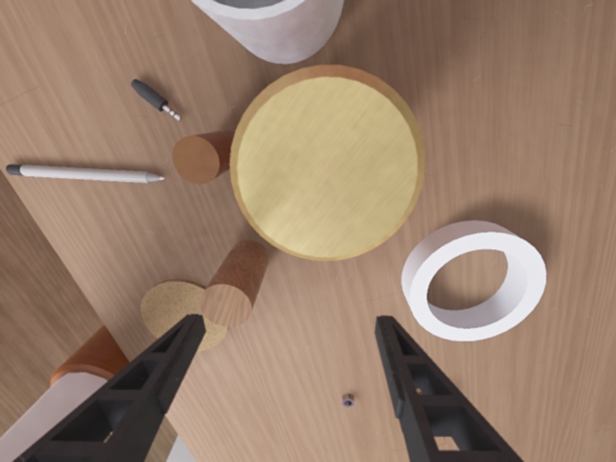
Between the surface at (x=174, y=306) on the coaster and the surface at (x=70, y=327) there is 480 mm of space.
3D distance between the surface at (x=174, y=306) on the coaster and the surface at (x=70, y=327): 480 mm
